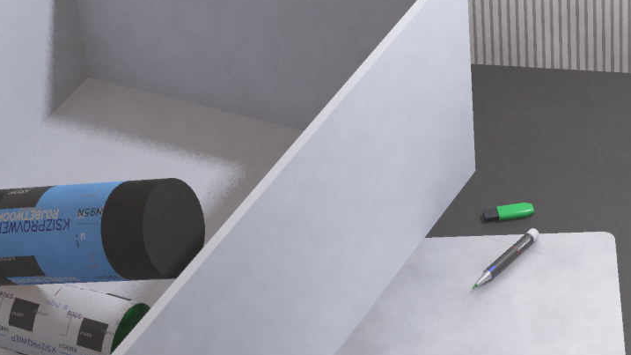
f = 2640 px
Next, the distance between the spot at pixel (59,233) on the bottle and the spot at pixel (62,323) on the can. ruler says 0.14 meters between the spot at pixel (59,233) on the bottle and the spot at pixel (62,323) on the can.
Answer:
0.14 meters
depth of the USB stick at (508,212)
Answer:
Approximately 3.08 meters
